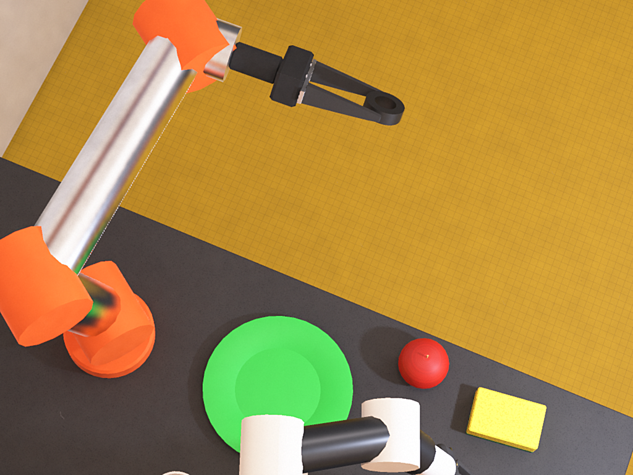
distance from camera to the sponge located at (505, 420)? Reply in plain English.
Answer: The camera is separated from the sponge located at (505, 420) by 6.4 ft.
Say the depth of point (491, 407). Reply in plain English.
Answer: The range from the camera to point (491, 407) is 6.4 ft.
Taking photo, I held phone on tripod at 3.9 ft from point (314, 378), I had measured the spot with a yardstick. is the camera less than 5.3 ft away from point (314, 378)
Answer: Yep.
